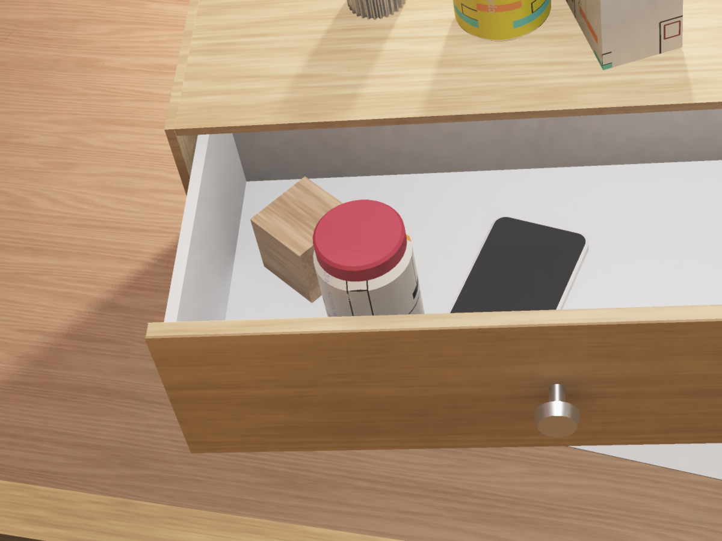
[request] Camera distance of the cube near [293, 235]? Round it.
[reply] Looks like 45 inches.
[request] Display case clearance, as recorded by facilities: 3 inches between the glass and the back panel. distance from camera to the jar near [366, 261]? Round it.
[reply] I'd estimate 41 inches.
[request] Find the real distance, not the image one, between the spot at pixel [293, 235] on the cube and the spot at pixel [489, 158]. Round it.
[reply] approx 7 inches
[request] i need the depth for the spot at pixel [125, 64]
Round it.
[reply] Estimated at 62 inches.
